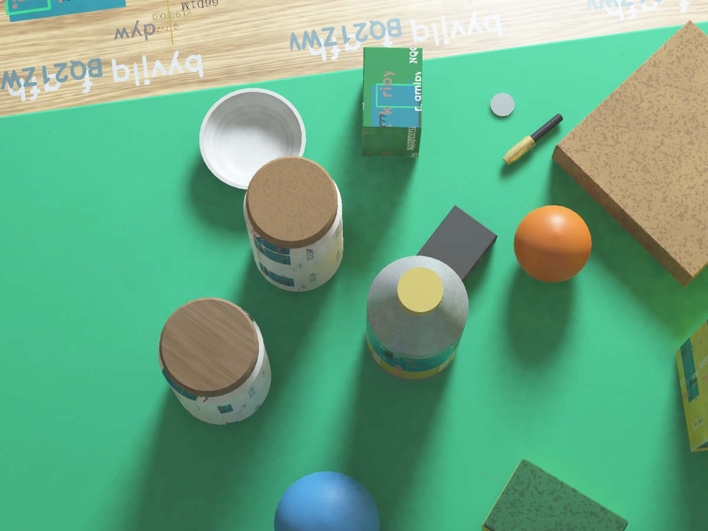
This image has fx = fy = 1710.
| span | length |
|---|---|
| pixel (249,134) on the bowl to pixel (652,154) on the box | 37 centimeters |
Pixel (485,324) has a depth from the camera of 154.7 centimeters.
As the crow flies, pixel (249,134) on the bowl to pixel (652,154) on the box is 37 centimeters.
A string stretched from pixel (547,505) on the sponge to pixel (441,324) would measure 20.5 centimeters.
